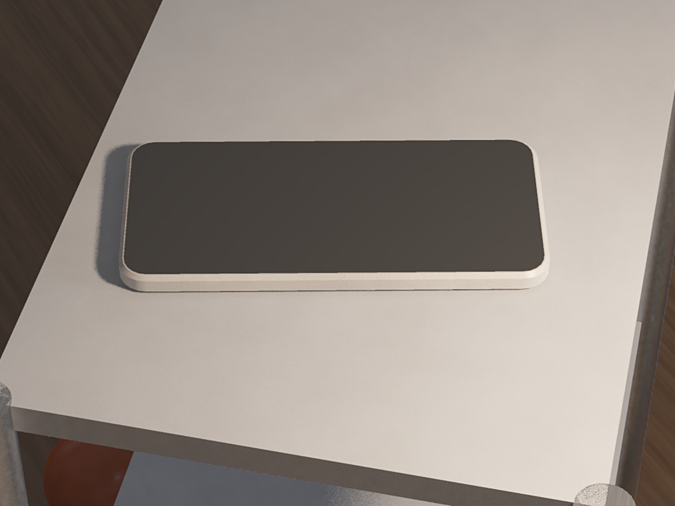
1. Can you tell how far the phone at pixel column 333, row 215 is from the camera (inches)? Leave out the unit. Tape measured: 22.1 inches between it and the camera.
22.1
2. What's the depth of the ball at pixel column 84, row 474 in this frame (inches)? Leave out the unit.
32.3
